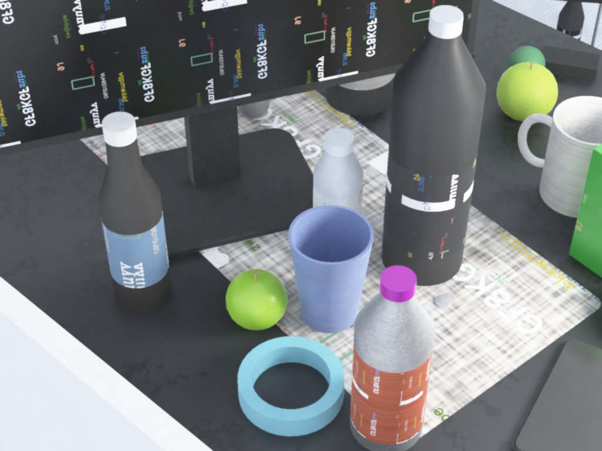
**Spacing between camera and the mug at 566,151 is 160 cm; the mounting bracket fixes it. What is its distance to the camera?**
160 cm.

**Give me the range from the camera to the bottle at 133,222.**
Approx. 141.4 cm.

